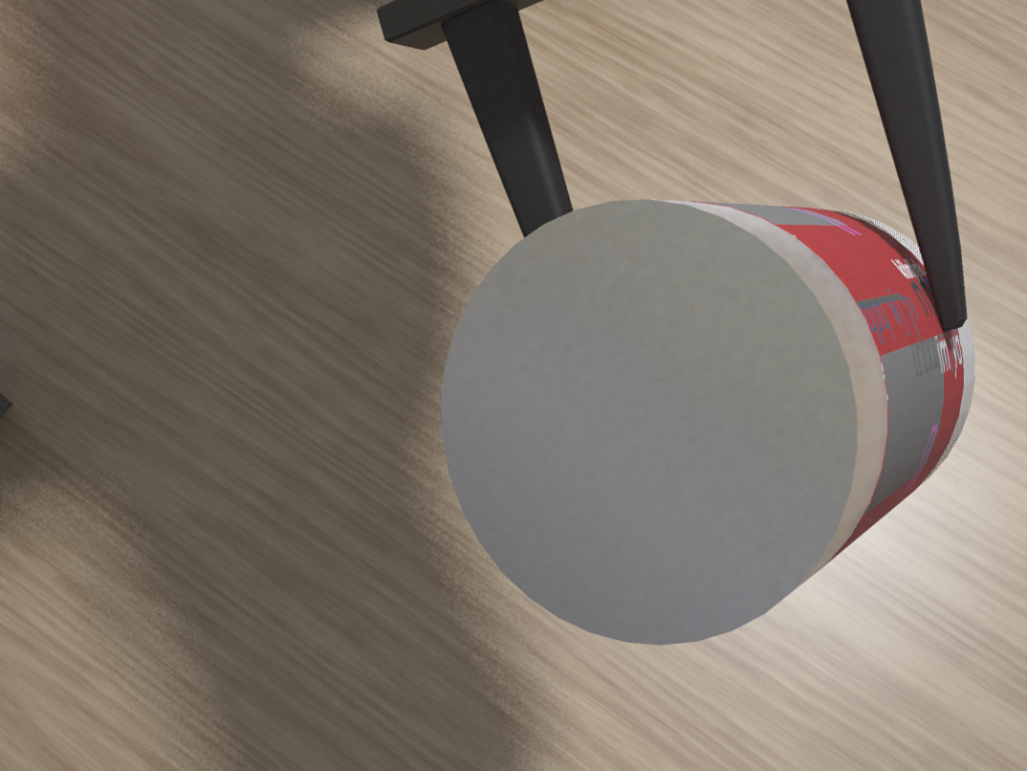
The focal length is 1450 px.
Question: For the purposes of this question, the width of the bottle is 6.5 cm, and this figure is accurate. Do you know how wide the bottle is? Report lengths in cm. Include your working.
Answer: Actual size = 6.5 cm (as stated)
So the width is 6.5 cm.
